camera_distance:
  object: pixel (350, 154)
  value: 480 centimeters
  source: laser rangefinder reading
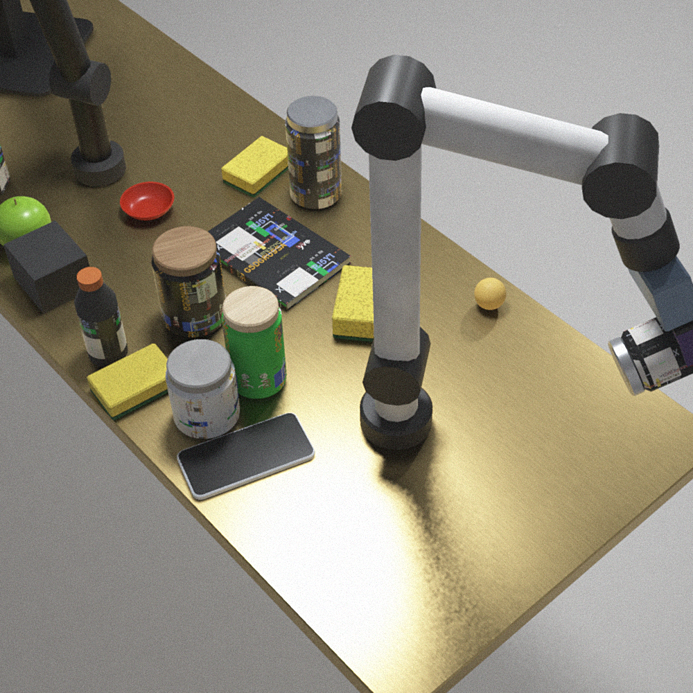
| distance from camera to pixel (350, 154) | 480 centimeters |
